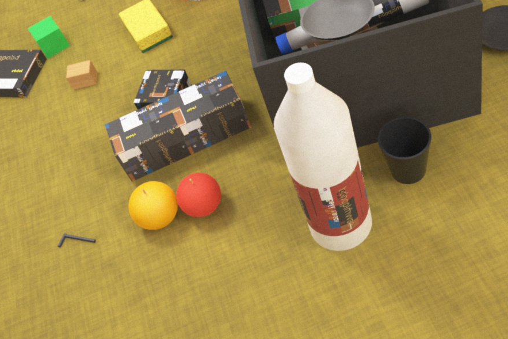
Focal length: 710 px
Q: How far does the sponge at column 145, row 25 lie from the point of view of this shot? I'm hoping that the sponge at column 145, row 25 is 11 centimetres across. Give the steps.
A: Real span ≈ 6.5 cm
Endpoints: (130, 33), (161, 16)
Span in the image = √((161 - 130)² + (33 - 16)²) = 35 px
Distance from the camera = focal length · real span / span in the image = 710 · 6.5 / 35 = 131.9 cm
